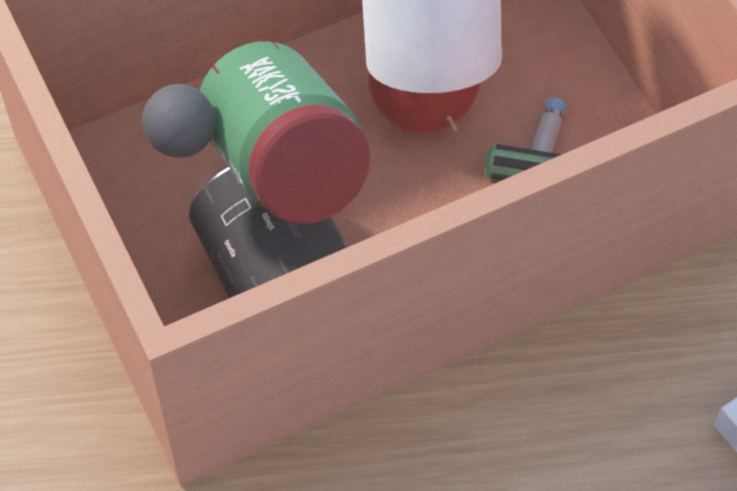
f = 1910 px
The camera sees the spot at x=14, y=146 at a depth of 1.19 m.
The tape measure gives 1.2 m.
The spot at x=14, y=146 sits 1.2 m from the camera.
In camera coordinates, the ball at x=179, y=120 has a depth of 1.02 m.
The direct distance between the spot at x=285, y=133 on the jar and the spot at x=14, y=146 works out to 0.27 m.
